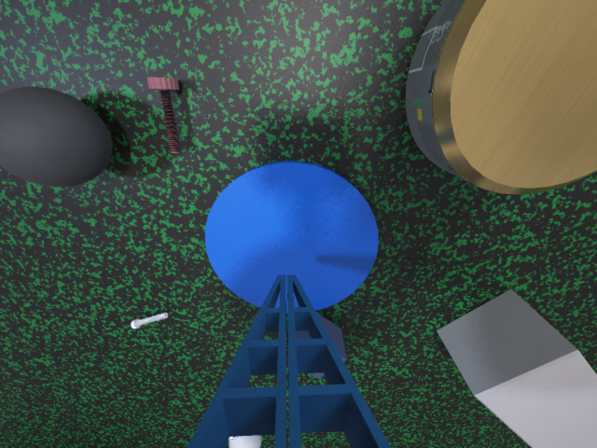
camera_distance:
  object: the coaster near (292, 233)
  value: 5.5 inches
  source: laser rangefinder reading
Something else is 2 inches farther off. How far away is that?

7.5 inches

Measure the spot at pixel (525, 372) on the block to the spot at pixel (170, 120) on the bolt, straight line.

approx. 8.2 inches

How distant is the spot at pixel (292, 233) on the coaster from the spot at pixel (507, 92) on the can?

approx. 4 inches

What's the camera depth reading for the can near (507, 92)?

approx. 3.2 inches

